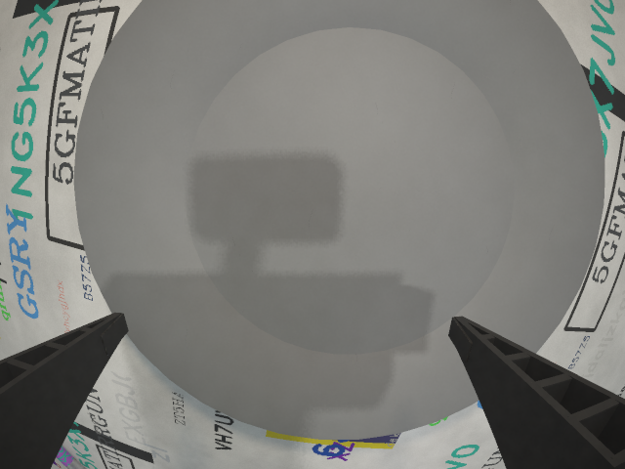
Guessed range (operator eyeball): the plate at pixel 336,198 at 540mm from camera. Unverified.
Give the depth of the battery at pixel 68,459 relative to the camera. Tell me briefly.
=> 190mm, roughly.
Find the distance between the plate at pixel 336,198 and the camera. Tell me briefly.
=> The depth is 127mm.
